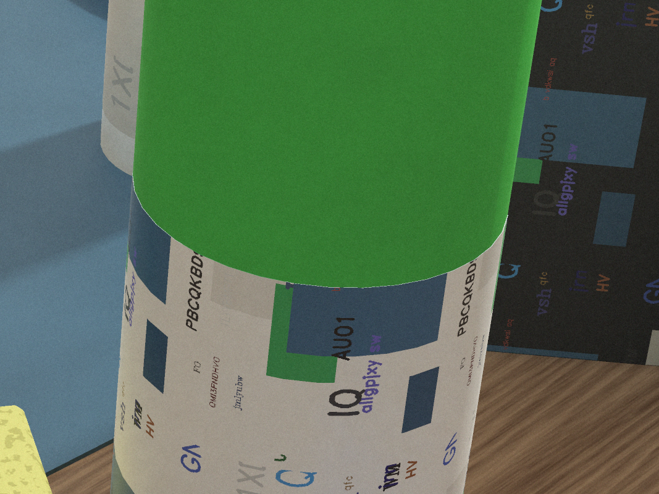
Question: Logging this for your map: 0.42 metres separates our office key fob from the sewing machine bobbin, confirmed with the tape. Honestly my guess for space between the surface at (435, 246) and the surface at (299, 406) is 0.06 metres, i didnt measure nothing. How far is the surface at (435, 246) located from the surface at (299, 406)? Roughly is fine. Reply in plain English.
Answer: Looks like 0.05 metres.

